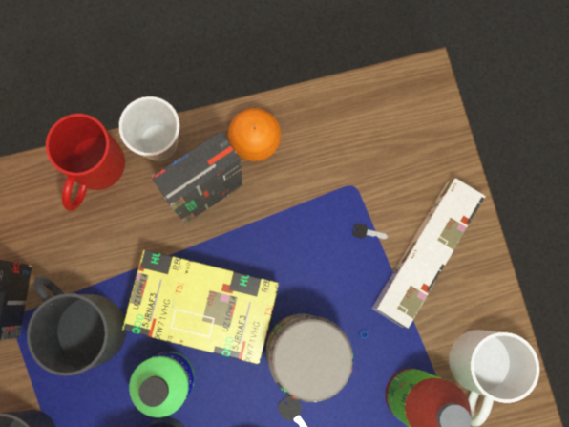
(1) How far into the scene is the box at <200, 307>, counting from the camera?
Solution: 781 mm.
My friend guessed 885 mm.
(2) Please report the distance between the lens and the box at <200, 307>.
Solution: 781 mm.
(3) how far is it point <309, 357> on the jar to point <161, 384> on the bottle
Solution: 156 mm.
